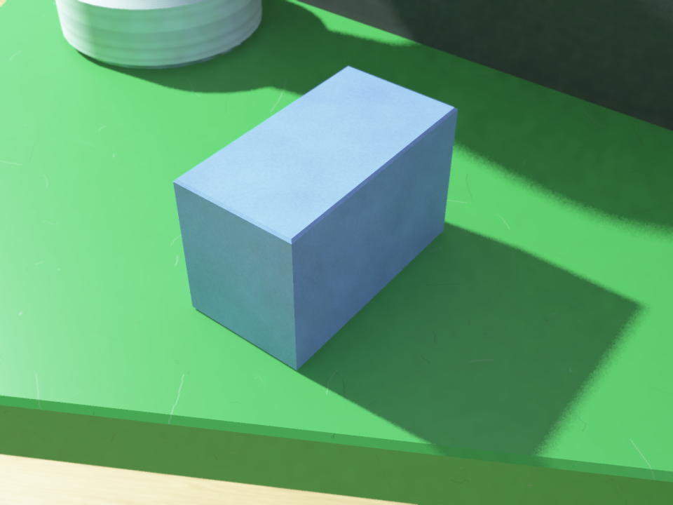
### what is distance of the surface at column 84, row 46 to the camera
15.2 in

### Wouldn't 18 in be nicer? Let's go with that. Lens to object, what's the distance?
15.2 in

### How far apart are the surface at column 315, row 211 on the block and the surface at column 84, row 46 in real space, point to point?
8.2 in

